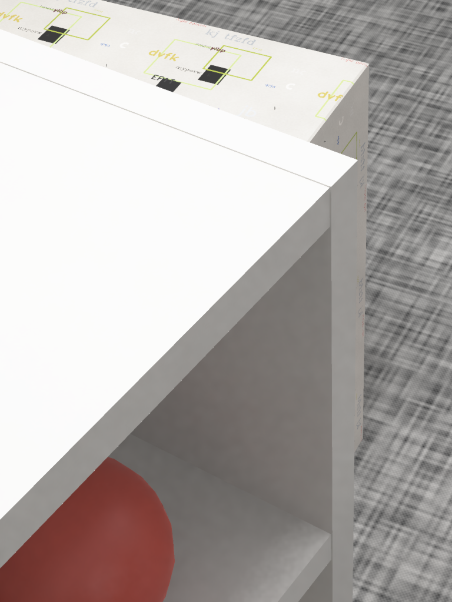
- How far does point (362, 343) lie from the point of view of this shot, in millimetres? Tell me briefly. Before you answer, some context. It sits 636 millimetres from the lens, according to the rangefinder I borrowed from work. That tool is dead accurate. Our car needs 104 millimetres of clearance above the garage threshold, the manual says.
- Relative to the camera, point (362, 343) sits at a depth of 636 millimetres.
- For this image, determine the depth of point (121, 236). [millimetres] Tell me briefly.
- Point (121, 236) has a depth from the camera of 356 millimetres.
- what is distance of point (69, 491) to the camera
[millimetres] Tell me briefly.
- Point (69, 491) has a depth from the camera of 313 millimetres.
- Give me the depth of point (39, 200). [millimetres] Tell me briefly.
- Relative to the camera, point (39, 200) sits at a depth of 367 millimetres.
